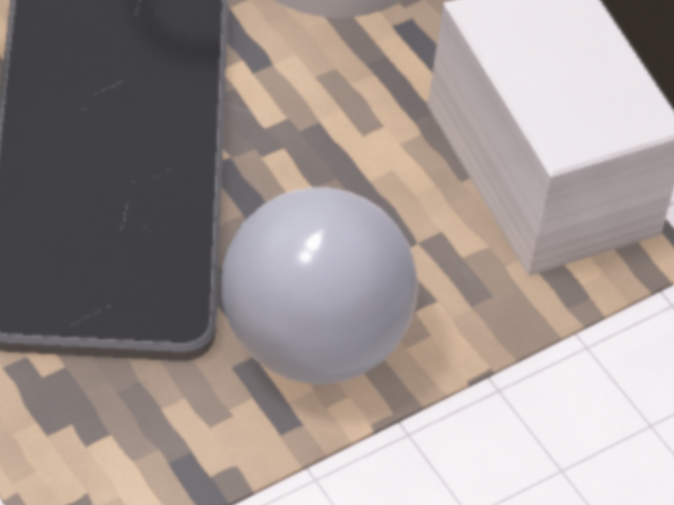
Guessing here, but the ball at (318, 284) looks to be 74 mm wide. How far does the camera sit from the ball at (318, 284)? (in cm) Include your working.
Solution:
Physical size ≈ 5.5 cm
Opposite edges: (250, 353), (388, 216)
Apparent size = √((388 − 250)² + (353 − 216)²) = 194 px
Focal length ≈ 2620 px
Depth = focal length × physical size ÷ apparent size = 2620 × 5.5 ÷ 194 = 74.3 cm
